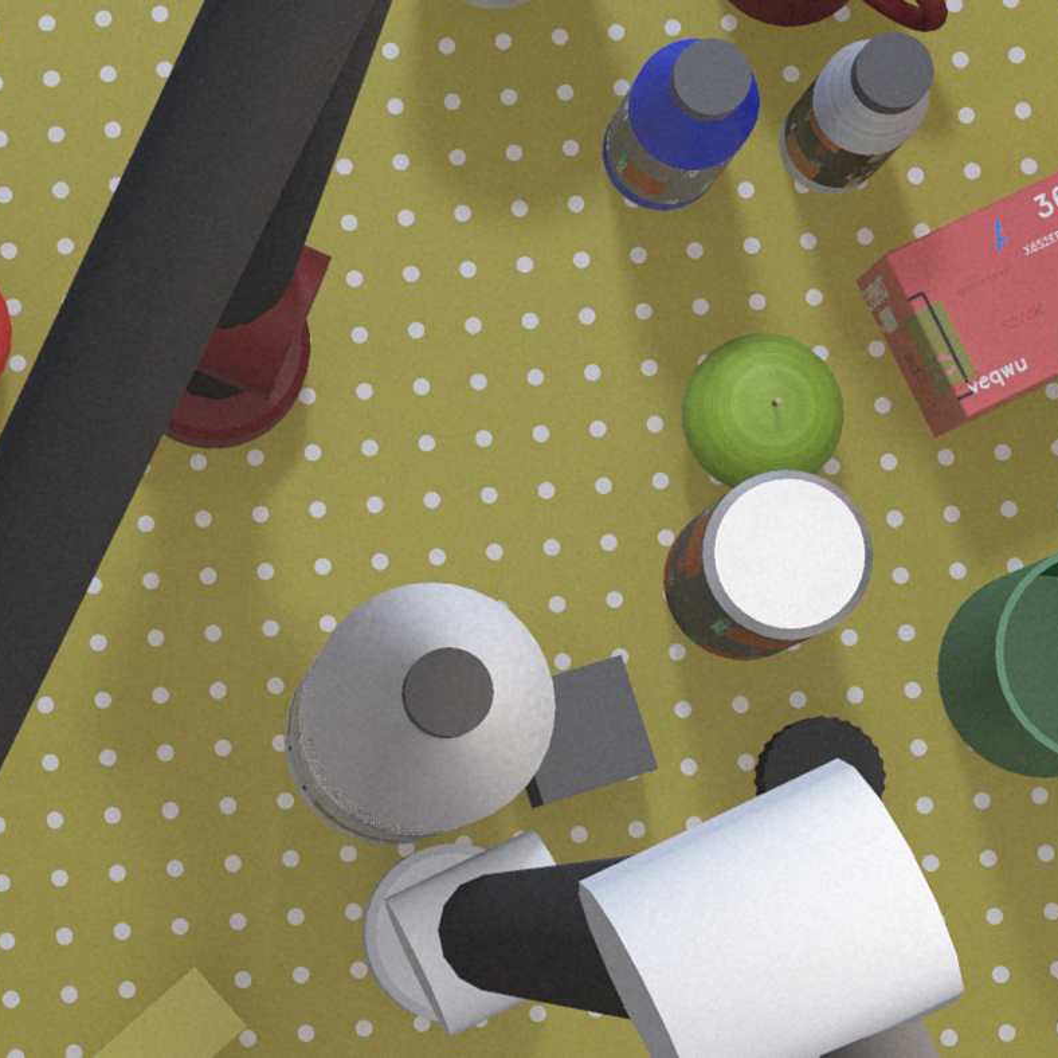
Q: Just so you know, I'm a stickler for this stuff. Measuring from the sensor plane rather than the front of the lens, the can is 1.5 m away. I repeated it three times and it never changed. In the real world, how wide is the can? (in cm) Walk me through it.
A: Depth = 150.0 cm (from the question)
Opposite edges: (730, 492), (804, 640)
Apparent size = √((804 - 730)² + (640 - 492)²) = 165 px
Focal length ≈ 3900 px
Real size = depth × apparent size / focal length = 150.0 × 165 / 3900 = 6.3 cm
